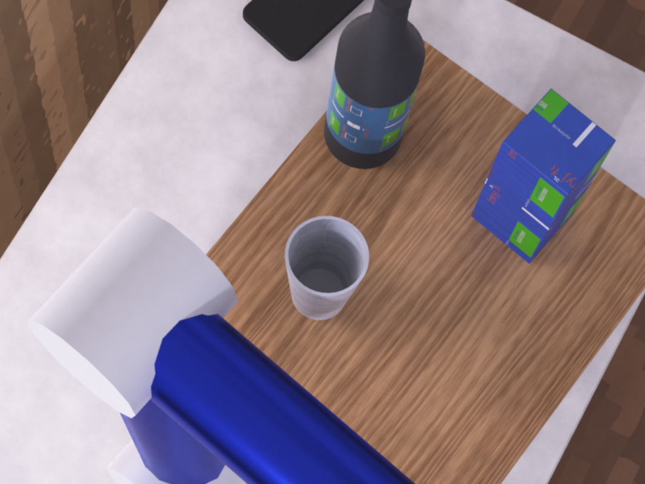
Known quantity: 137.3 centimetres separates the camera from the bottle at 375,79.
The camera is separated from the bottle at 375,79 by 137.3 centimetres.
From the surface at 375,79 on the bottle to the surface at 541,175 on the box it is 14.5 centimetres.
